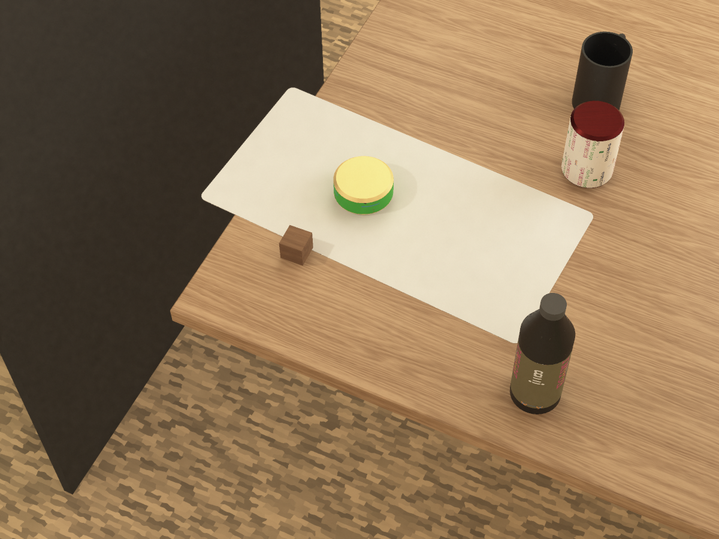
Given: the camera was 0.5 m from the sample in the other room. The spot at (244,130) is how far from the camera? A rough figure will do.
That's 2.6 m.
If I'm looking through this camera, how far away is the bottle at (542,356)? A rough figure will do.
Looks like 1.5 m.
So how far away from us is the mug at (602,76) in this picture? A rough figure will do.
It's roughly 1.8 m from the lens.
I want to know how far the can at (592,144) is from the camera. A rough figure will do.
I'd estimate 1.7 m.
